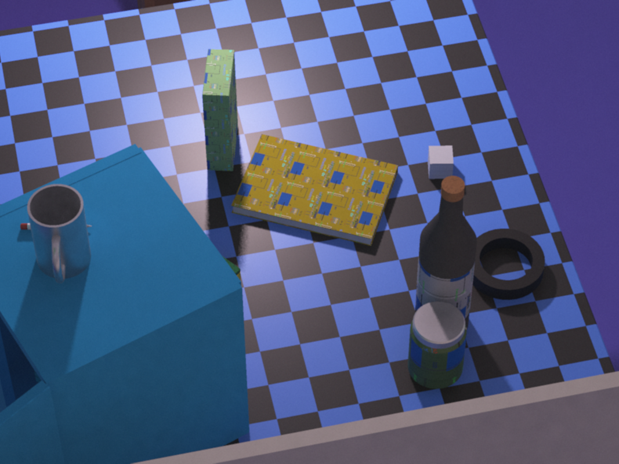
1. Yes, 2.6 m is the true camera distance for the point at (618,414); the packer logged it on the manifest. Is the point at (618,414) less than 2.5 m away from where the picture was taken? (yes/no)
No.
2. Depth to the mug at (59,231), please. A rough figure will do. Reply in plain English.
The distance between the lens and the mug at (59,231) is 2.6 m.
